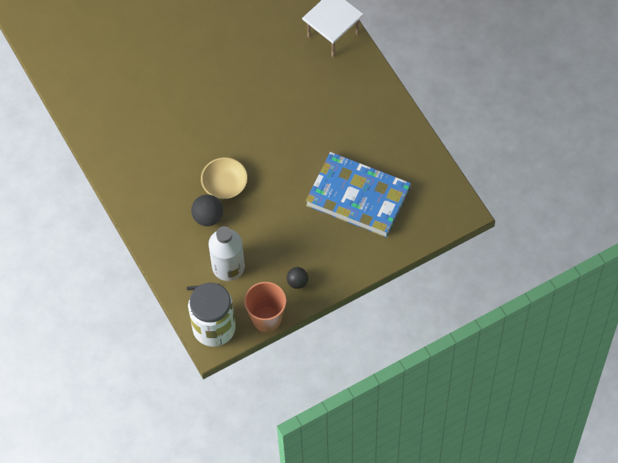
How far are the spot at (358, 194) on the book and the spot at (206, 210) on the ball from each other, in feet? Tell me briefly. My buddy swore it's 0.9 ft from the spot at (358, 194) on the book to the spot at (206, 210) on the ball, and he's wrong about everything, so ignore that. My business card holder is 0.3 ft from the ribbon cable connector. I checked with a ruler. I'd say 1 ft.
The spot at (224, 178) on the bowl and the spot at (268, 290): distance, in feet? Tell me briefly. It comes to 1 ft.
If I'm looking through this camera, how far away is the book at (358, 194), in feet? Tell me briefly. It's about 12.7 ft away.
